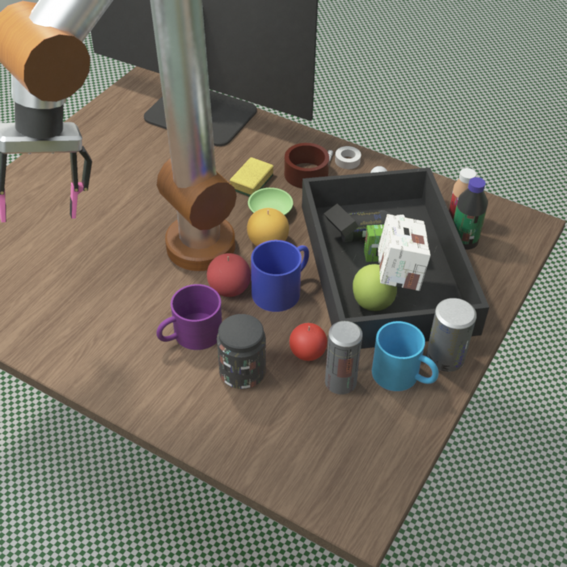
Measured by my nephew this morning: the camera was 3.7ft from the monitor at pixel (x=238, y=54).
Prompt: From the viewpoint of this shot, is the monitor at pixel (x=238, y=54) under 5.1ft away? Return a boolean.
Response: True

